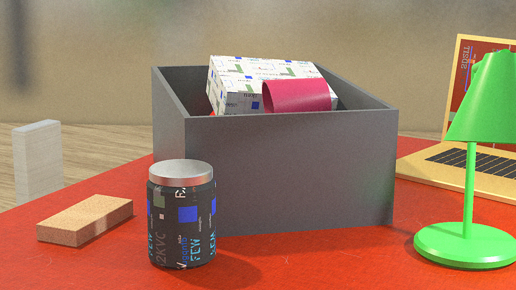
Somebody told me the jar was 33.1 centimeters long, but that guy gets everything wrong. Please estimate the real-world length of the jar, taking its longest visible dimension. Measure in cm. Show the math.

Depth ≈ 107.6 cm
Opposite edges: (181, 159), (181, 269)
Apparent size = 269 - 159 = 110 px
Focal length ≈ 860 px
Physical size = depth * apparent size / focal length = 107.6 * 110 / 860 = 13.8 cm
